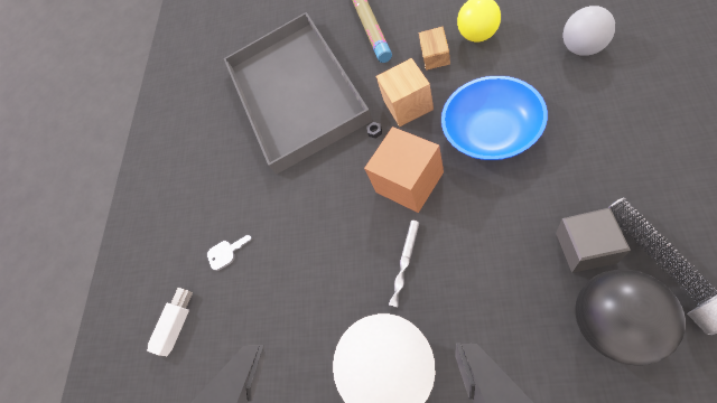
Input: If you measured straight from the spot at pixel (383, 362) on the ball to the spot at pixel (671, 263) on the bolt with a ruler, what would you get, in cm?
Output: 19.7 cm
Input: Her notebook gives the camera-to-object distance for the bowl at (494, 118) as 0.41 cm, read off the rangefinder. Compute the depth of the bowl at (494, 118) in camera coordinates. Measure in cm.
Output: 0.41 cm can't be right. It looks like about 36.9 cm.
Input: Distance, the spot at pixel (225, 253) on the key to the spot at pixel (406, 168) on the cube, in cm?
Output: 18.3 cm
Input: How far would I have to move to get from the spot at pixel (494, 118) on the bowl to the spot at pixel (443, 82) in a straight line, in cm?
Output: 6.7 cm
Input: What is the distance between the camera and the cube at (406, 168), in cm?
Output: 32.5 cm
